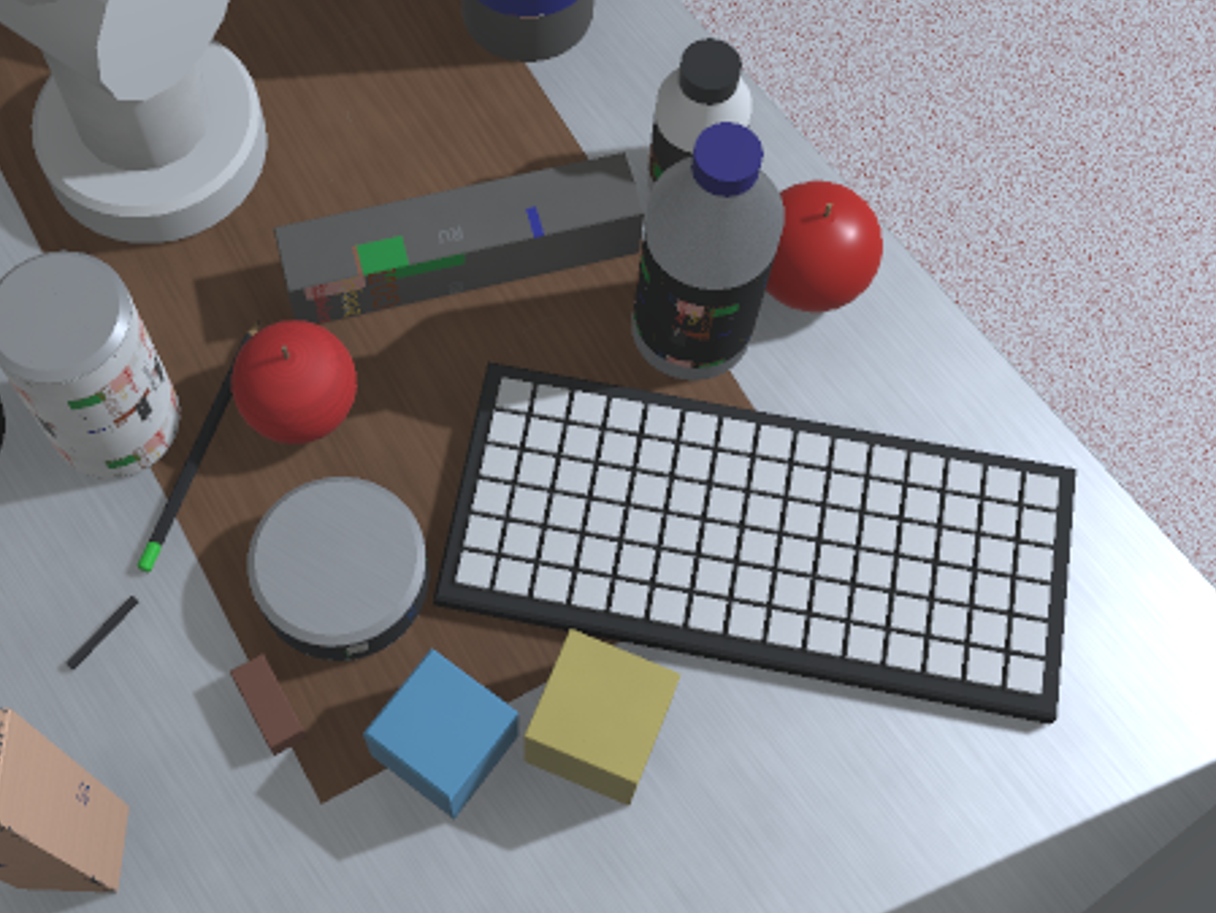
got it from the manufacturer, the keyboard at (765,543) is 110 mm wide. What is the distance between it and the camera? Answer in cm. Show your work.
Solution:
Physical size = 11.0 cm (given)
Edges: (743, 665), (788, 417)
Apparent size = sqrt((788 - 743)**2 + (665 - 417)**2) = 252 px
Focal length ~ 1630 px
Depth = focal length * physical size / apparent size = 1630 * 11.0 / 252 = 71.2 cm
